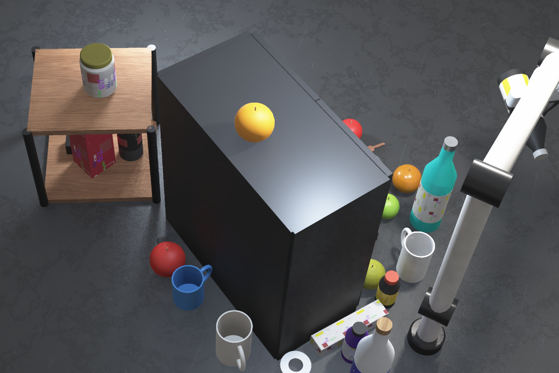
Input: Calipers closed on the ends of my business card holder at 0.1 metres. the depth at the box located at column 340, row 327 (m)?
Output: About 2.02 metres
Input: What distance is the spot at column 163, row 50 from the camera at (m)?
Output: About 2.54 metres
